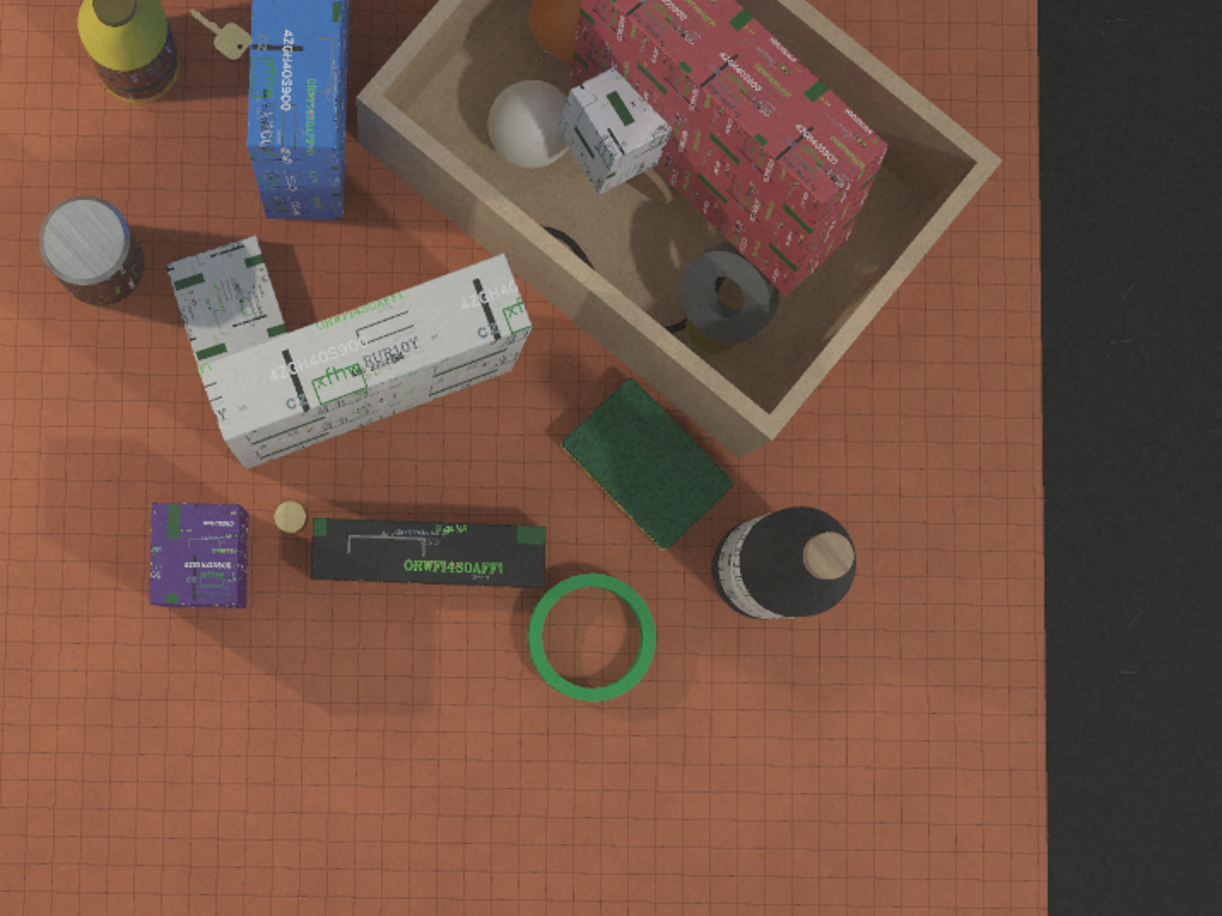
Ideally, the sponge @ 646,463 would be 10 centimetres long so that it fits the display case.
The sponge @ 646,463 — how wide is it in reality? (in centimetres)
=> 8 centimetres
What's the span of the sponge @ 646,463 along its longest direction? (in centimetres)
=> 11 centimetres
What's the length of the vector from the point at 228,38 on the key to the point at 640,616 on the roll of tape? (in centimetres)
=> 55 centimetres
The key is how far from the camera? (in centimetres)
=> 201 centimetres
